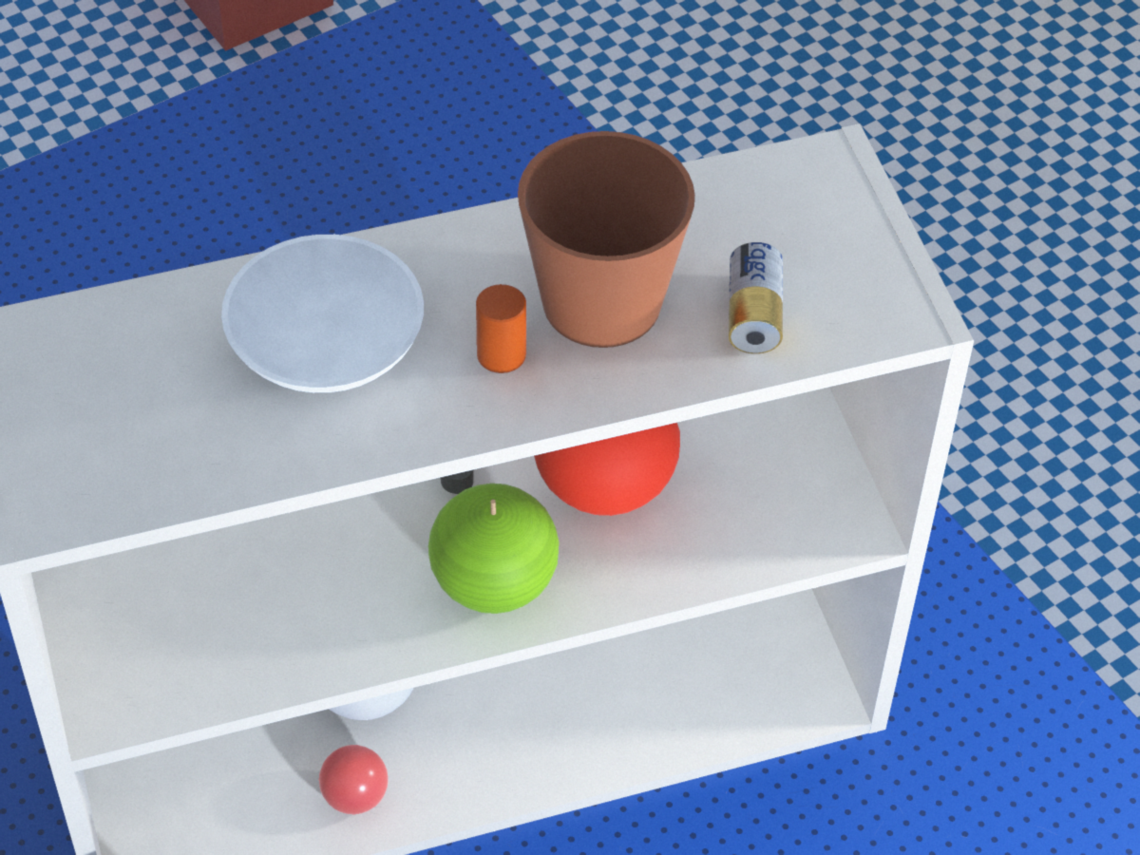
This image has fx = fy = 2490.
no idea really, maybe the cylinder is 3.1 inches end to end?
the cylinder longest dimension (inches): 1.7
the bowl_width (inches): 3.8
